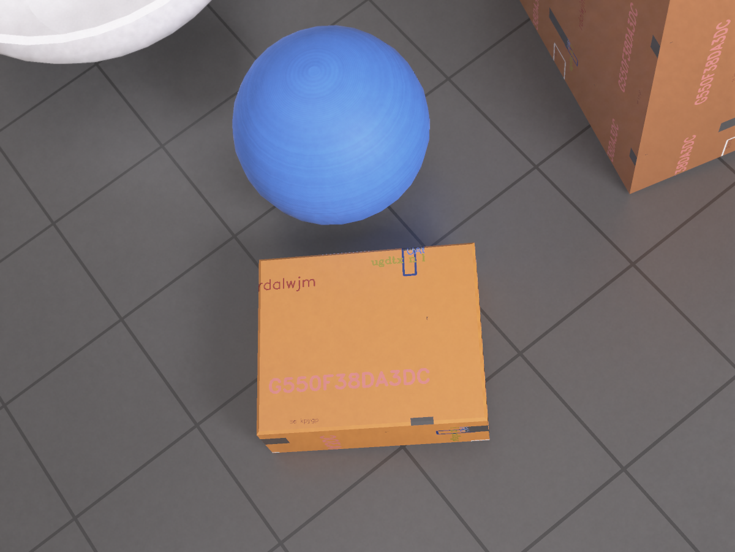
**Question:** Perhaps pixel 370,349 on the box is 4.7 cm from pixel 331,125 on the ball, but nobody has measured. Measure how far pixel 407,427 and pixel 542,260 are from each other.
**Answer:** About 6.9 cm.

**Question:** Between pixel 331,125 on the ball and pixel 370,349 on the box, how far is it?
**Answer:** About 6.1 cm.

